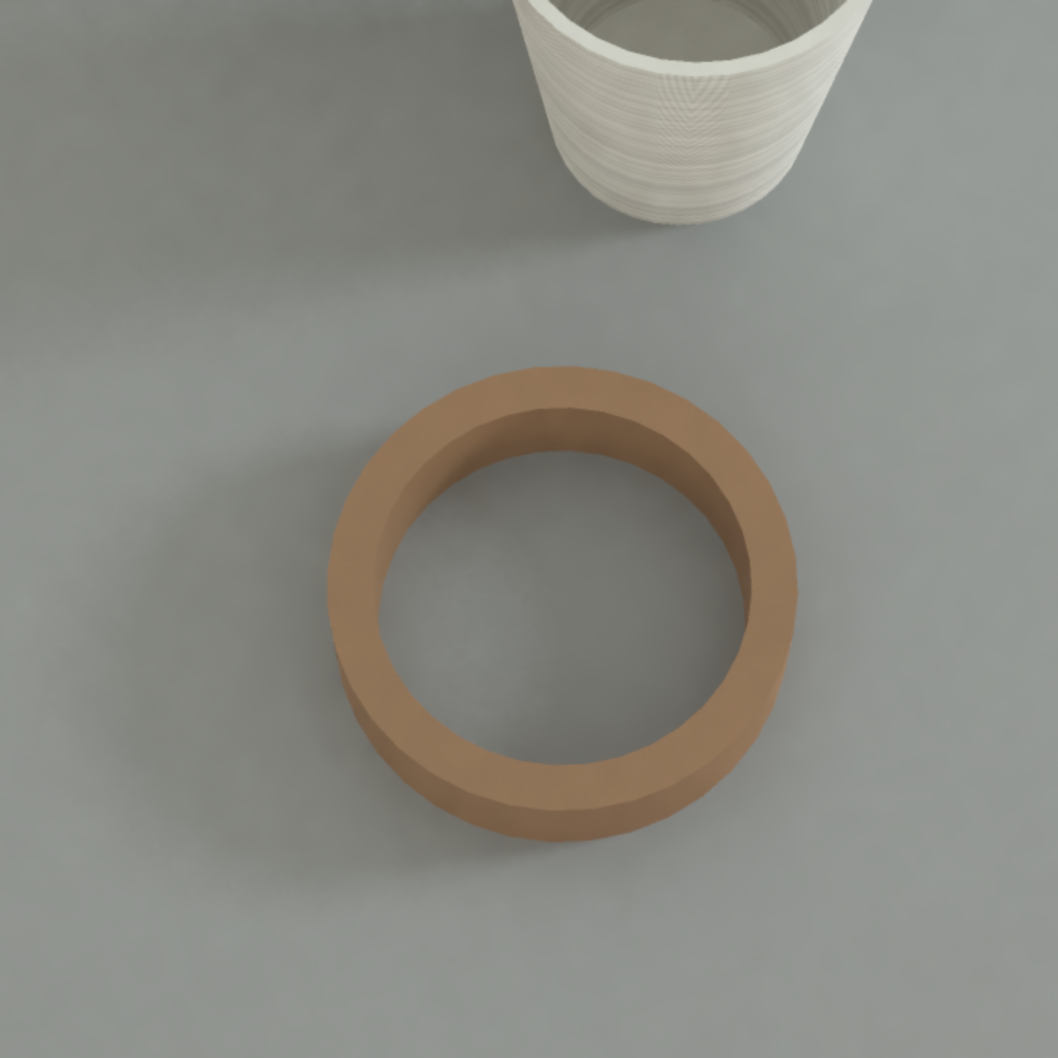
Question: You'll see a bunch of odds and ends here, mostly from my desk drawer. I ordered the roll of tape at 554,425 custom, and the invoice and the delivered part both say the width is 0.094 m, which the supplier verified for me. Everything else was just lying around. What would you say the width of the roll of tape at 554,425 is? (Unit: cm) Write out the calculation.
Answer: Actual span ~ 9.4 cm (given)
No estimate is needed, so the answer is 9.4 cm.
